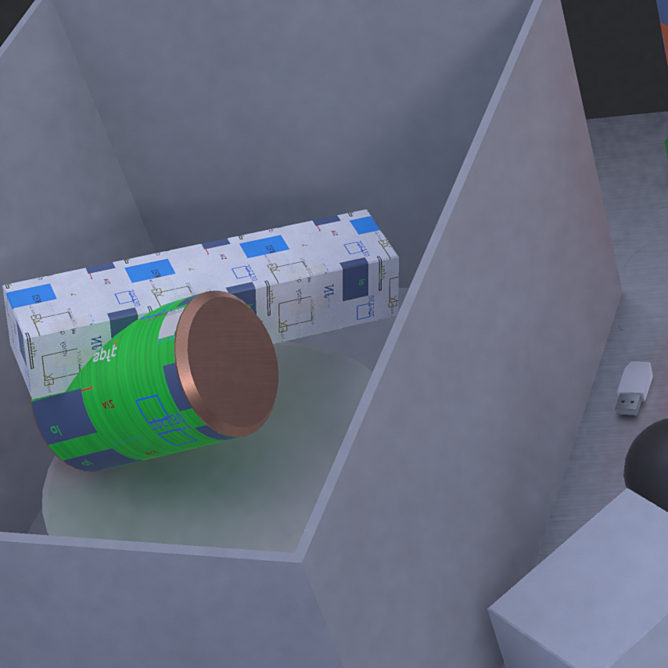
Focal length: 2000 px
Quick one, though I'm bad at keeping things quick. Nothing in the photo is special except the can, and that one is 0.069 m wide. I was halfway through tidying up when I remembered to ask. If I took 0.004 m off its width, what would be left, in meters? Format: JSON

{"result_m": 0.065}

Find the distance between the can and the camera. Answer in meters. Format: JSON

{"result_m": 0.961}

